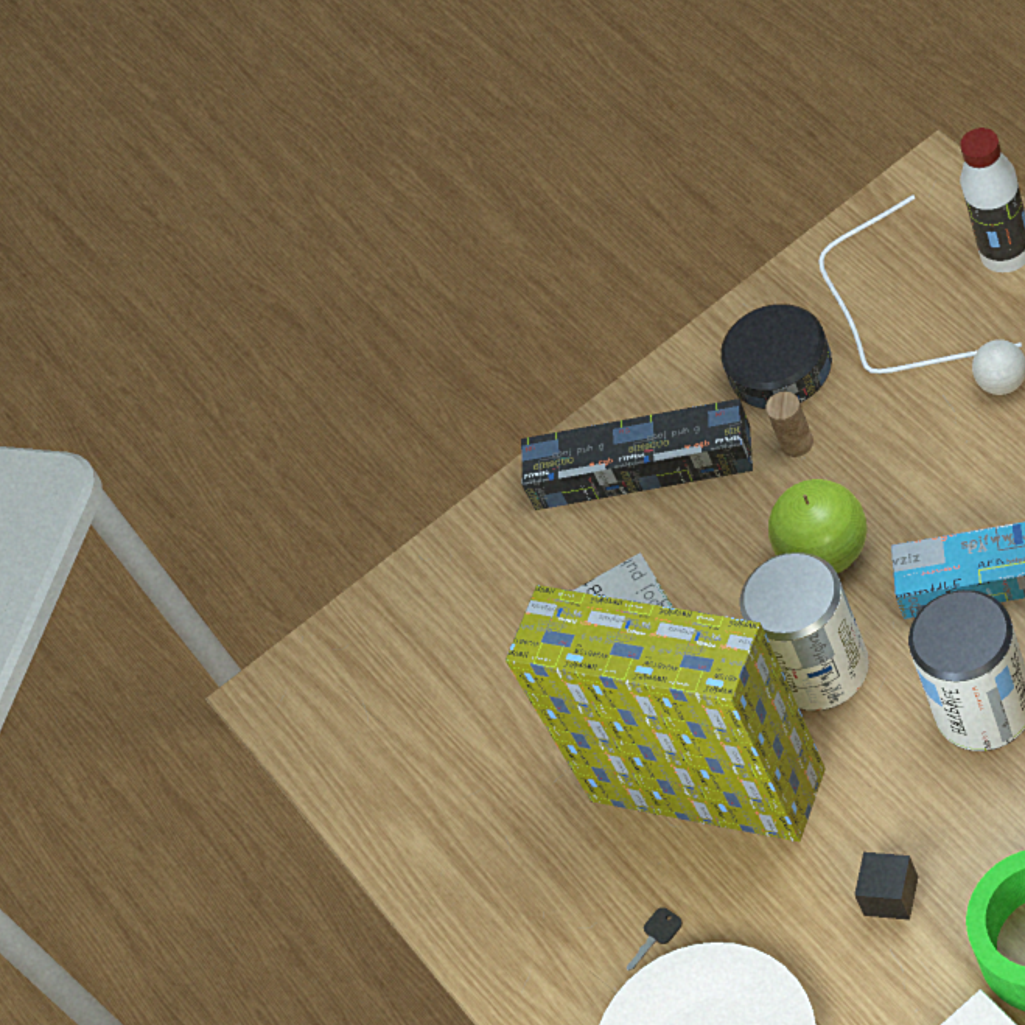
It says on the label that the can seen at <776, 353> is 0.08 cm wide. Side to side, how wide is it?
I think there's been a mix-up: it looks like 0.08 meters, not 0.08 cm.
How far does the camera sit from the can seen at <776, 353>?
2.19 meters
